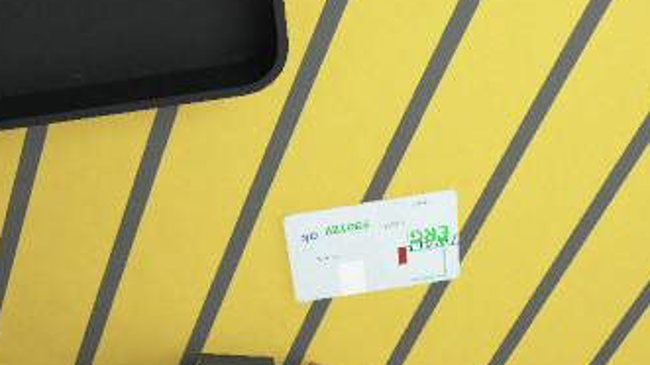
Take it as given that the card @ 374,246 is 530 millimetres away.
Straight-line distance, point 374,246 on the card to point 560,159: 136 millimetres.
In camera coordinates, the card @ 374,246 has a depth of 530 millimetres.
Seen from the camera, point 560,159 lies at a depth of 519 millimetres.
